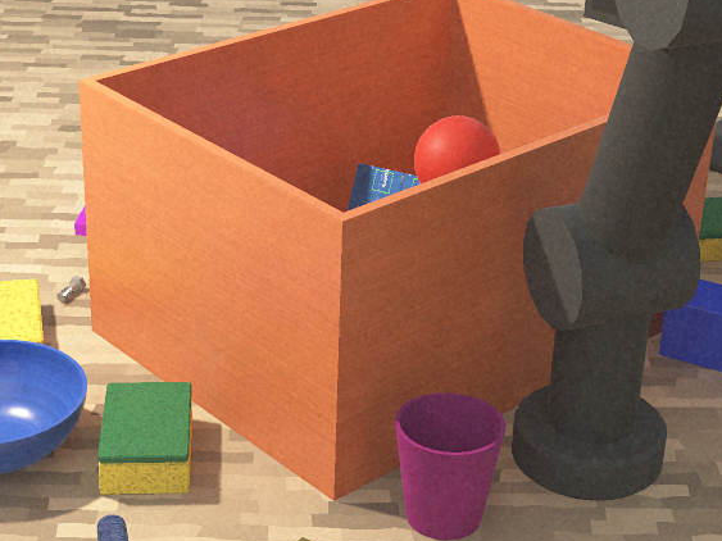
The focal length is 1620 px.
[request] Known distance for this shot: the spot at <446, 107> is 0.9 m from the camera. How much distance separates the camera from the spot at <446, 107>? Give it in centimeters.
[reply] 90 cm.
